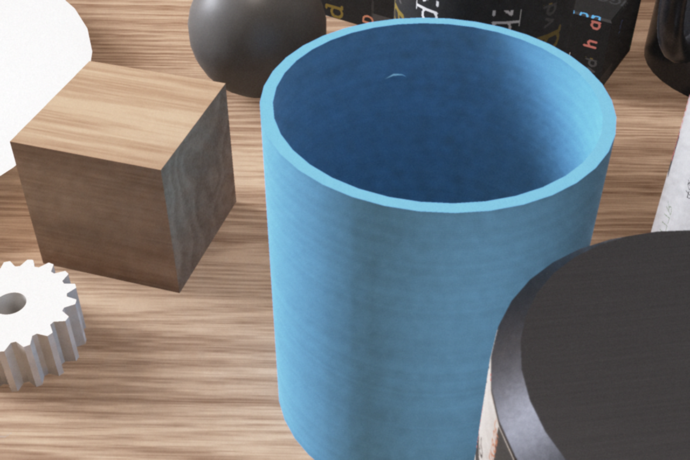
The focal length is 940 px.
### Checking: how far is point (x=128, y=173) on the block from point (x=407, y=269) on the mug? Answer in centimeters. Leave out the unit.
11.7

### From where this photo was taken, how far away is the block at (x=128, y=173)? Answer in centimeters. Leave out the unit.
28.1

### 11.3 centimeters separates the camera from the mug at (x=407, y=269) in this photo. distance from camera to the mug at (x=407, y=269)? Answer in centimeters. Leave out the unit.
11.3

